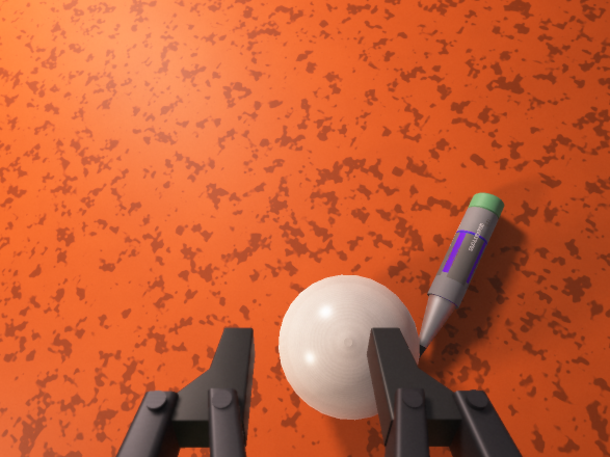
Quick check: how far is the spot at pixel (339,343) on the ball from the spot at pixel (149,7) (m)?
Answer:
0.314 m.
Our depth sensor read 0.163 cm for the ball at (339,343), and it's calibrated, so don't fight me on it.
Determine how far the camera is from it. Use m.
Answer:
I think there's been a mix-up: it looks like 0.163 m, not 0.163 cm.
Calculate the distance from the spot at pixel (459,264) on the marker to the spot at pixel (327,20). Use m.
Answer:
0.208 m.
